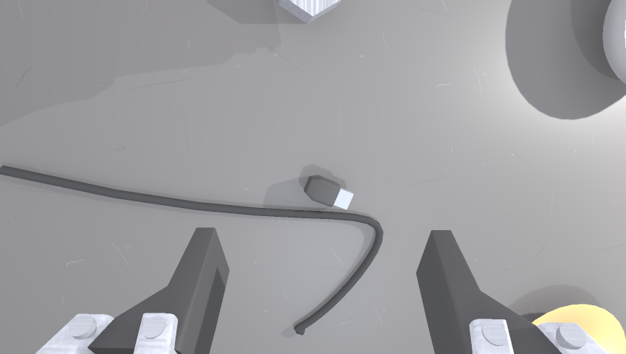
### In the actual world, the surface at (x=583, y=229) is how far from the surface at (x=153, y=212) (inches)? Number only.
15

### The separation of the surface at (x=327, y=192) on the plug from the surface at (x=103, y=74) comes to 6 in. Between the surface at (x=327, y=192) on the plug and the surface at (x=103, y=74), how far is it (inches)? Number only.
6

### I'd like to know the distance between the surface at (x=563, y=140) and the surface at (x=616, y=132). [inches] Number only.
2

